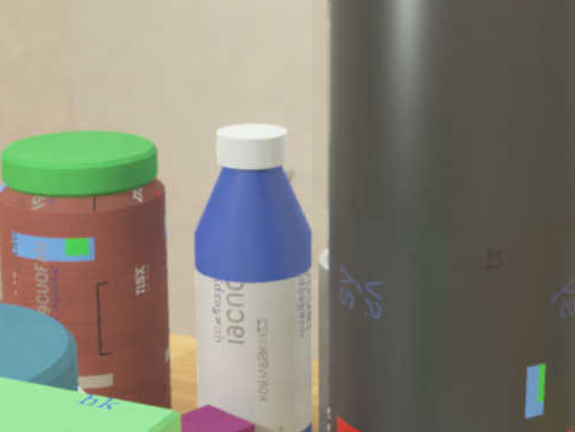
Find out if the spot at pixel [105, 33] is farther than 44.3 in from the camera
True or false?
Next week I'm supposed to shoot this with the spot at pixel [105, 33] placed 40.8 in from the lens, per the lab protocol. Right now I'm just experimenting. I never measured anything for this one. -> true
